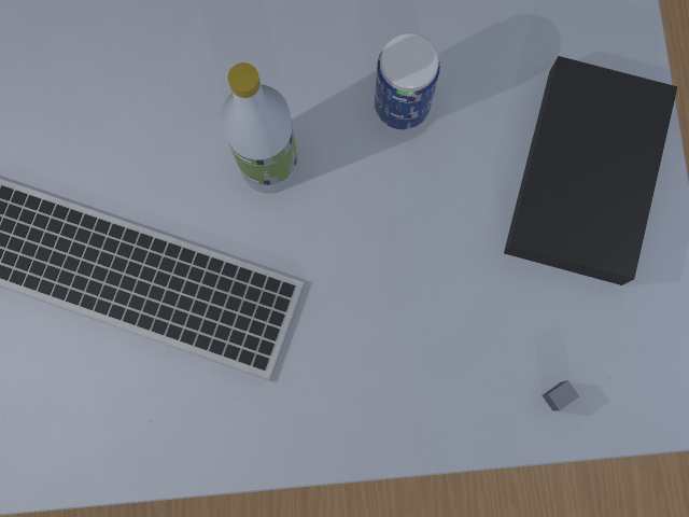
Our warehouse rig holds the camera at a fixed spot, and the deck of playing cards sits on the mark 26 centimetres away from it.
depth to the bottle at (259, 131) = 96 centimetres
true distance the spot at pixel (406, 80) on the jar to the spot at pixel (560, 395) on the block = 41 centimetres
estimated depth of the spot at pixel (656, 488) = 174 centimetres
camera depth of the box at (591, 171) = 112 centimetres
